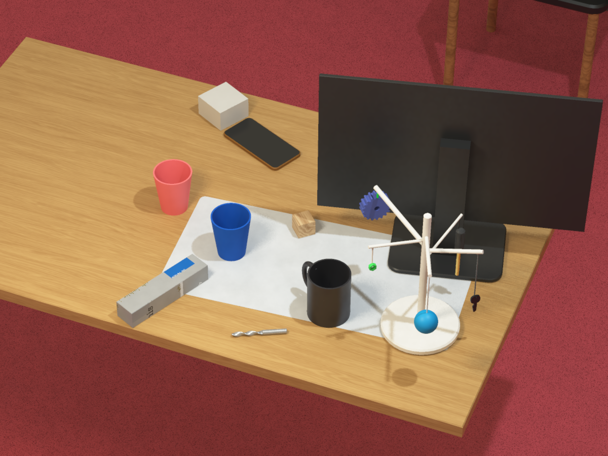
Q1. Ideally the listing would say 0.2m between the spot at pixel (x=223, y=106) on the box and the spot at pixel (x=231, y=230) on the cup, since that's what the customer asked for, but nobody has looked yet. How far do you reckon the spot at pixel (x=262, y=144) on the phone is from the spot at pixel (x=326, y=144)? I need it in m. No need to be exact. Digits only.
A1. 0.4

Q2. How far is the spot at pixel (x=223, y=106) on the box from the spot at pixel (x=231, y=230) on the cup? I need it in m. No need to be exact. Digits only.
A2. 0.4

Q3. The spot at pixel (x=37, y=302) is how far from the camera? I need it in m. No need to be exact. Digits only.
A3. 3.6

